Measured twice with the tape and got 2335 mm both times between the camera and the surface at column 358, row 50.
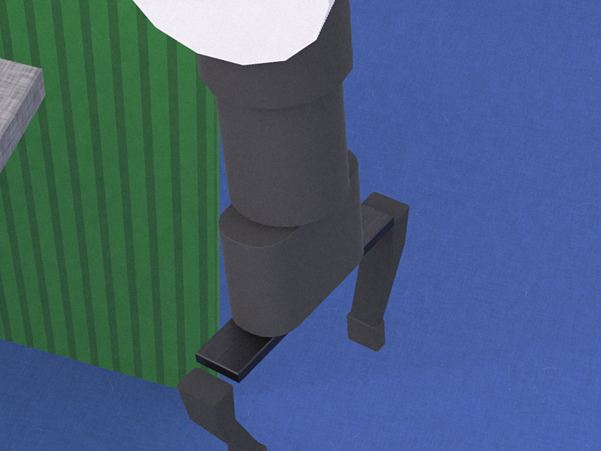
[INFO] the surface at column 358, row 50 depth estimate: 2335 mm
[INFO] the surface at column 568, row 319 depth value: 2033 mm
